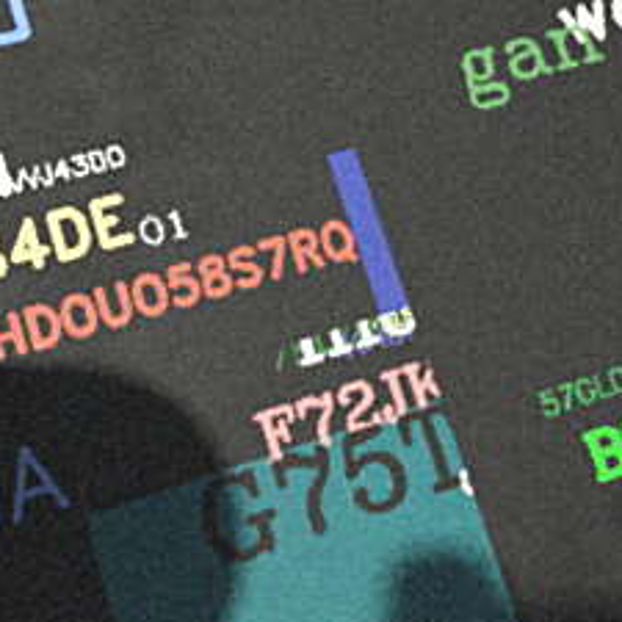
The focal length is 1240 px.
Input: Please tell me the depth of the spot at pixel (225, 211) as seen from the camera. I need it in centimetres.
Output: 29.3
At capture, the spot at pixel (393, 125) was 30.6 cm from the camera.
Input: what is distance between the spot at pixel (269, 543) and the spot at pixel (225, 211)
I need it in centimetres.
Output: 7.6
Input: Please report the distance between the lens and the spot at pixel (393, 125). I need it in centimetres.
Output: 30.6
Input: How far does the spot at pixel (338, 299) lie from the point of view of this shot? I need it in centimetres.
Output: 29.6
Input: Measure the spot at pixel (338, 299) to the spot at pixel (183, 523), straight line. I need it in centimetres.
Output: 6.2
